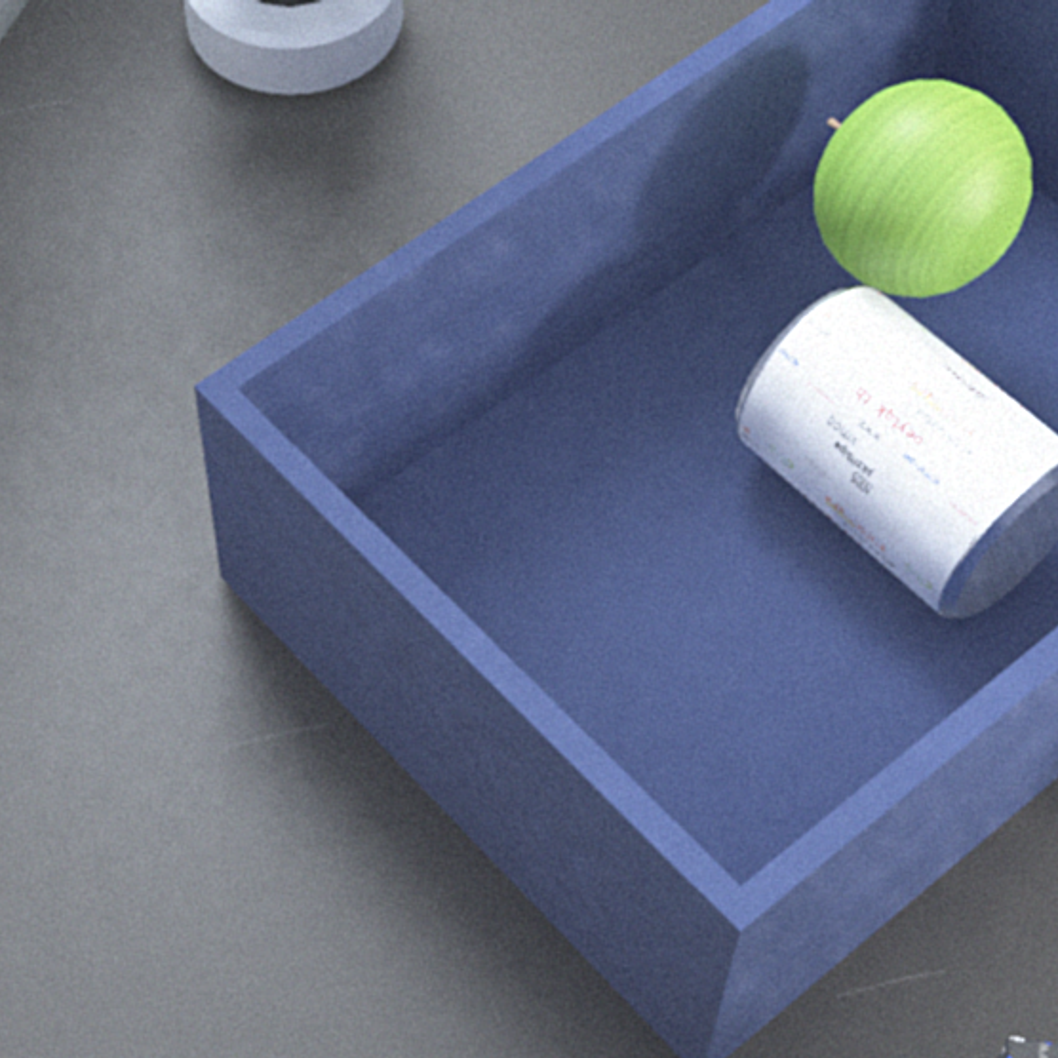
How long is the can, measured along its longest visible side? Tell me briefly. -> 5 inches.
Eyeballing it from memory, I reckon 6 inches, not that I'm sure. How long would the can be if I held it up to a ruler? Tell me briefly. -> close to 5 inches
